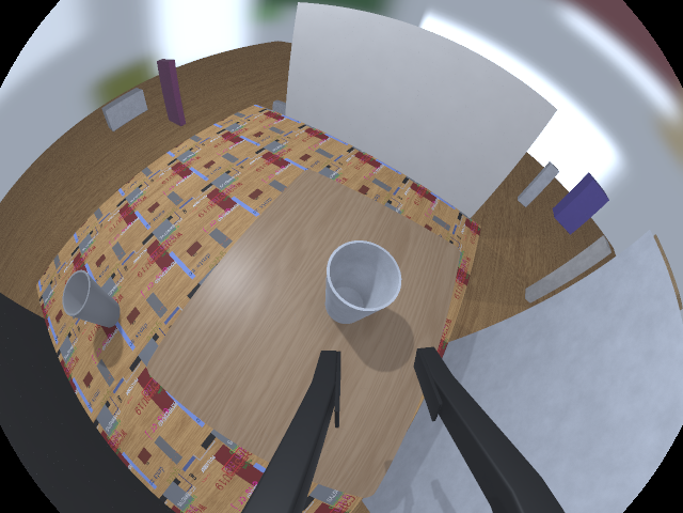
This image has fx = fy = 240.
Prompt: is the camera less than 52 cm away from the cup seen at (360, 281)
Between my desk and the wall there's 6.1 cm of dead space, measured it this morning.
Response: yes

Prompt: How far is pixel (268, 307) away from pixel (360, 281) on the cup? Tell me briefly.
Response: 13.4 cm

